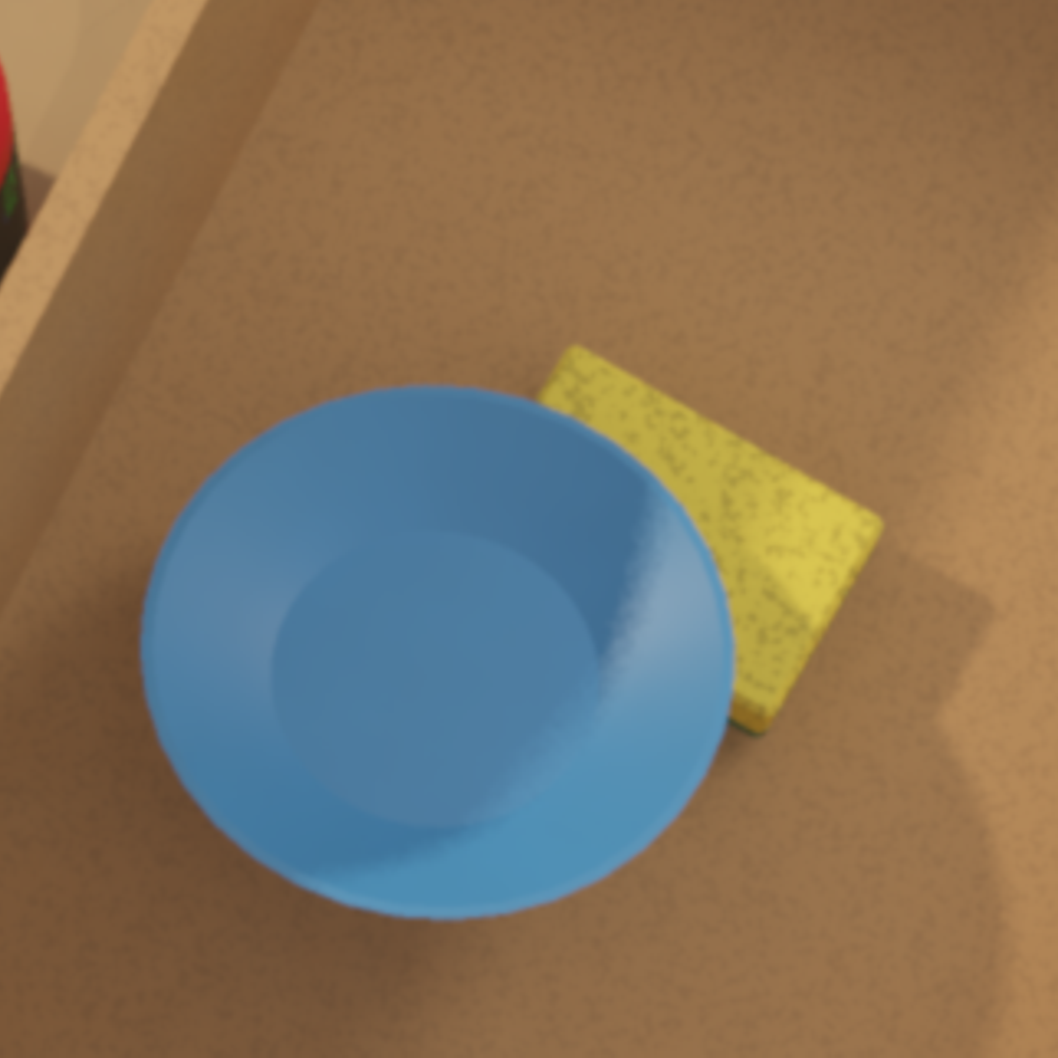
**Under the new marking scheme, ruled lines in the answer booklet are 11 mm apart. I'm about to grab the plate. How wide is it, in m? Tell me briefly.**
The plate has a width of 0.15 m.

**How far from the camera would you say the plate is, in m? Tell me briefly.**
The plate has a depth from the camera of 1.35 m.

